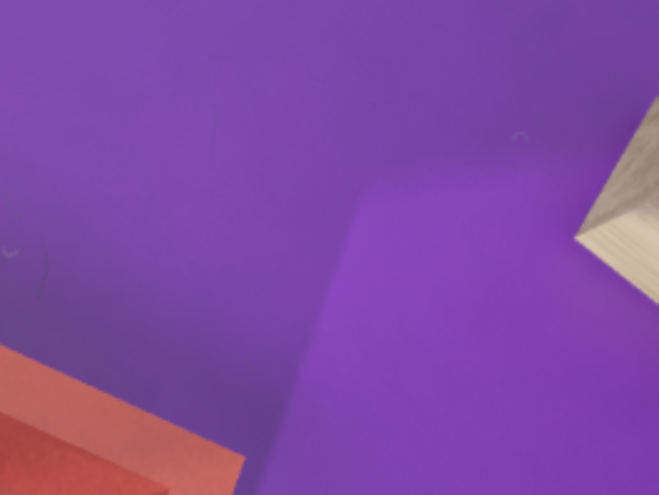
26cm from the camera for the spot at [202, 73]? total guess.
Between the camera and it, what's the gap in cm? 20cm
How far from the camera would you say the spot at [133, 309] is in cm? 19cm
